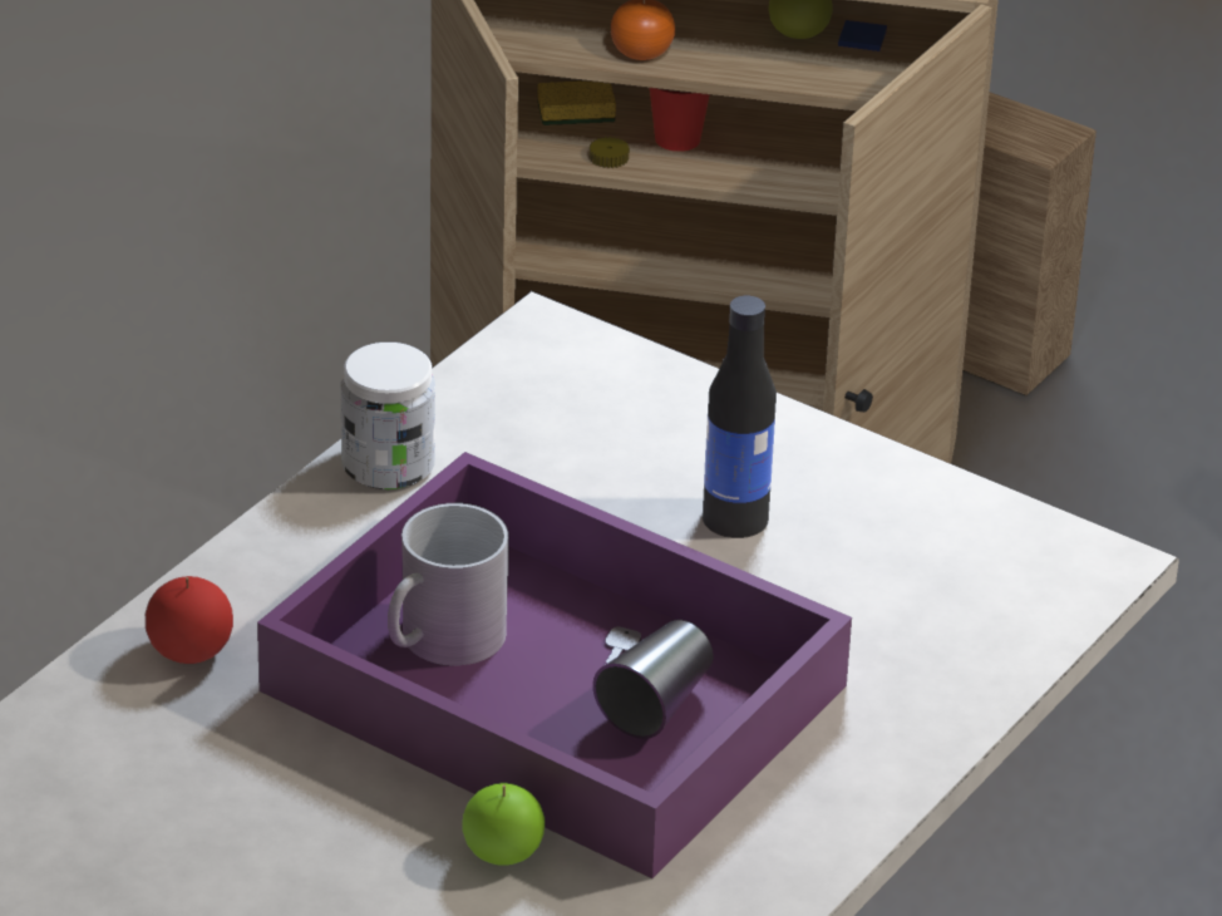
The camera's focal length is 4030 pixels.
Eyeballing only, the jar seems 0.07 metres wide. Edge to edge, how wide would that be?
About 0.08 metres.
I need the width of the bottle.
It measures about 0.06 metres.
